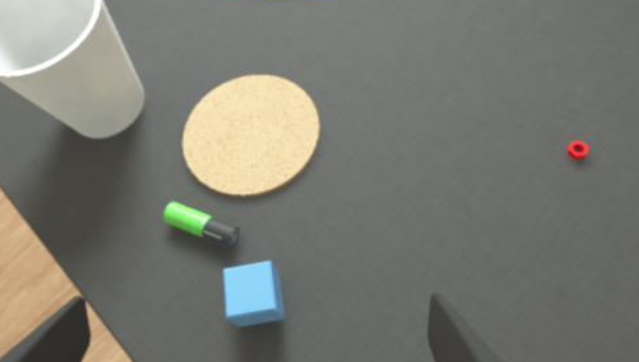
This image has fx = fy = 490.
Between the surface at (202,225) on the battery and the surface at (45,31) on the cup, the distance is 0.186 m.
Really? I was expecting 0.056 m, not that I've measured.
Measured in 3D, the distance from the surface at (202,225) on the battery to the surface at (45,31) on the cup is 0.186 m.
